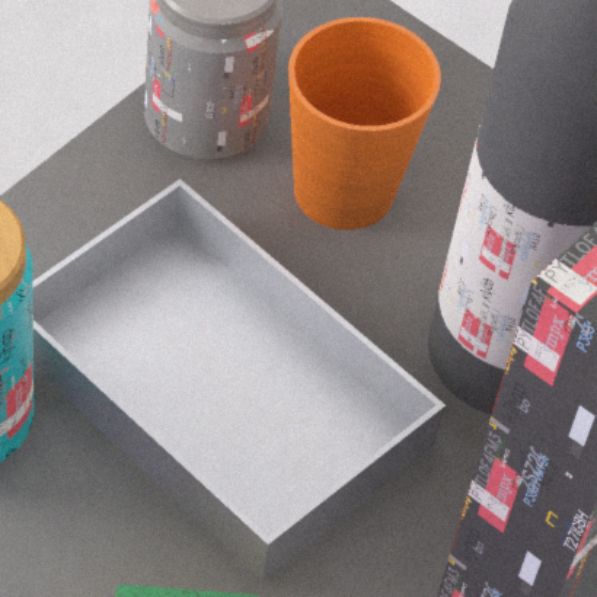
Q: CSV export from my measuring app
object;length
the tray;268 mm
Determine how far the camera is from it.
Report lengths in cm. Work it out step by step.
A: True span ≈ 26.8 cm, as given
Opposite edges: (88, 245), (362, 501)
Span in the image = √((362 - 88)² + (501 - 245)²) = 375 px
Focal length ≈ 2250 px
Distance from the camera = focal length · true span / span in the image = 2250 · 26.8 / 375 = 160.8 cm
